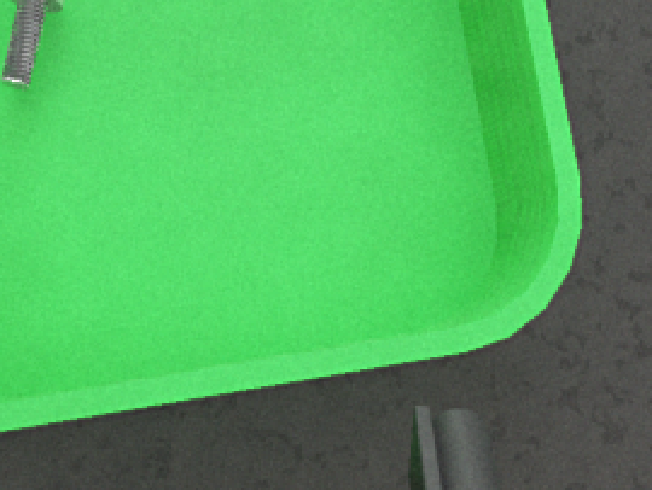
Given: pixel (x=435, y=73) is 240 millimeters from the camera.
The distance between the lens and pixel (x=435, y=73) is 240 millimeters.
